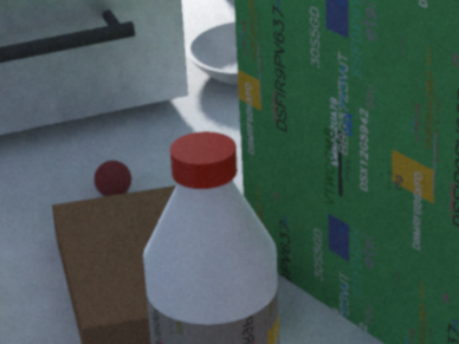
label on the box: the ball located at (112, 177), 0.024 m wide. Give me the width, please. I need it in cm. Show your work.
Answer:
Physical span = 2.4 cm (your figure)
There's nothing to calculate: the width is 2.4 cm.
